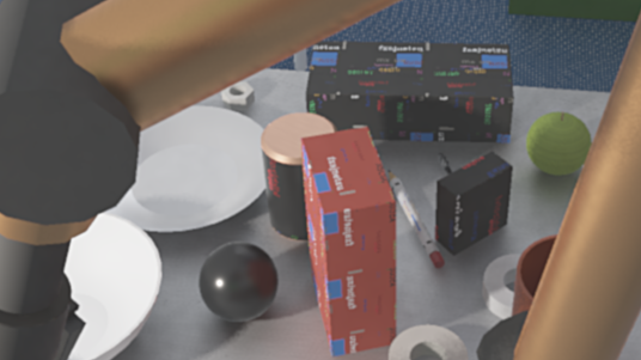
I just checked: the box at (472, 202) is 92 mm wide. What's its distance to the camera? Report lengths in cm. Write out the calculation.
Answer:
Physical size ~ 9.2 cm, as given
Edges: (435, 224), (511, 179)
Size in the image = sqrt((511 - 435)**2 + (224 - 179)**2) = 88 px
Focal length ~ 990 px
Distance = focal length * physical size / size in the image = 990 * 9.2 / 88 = 103.5 cm
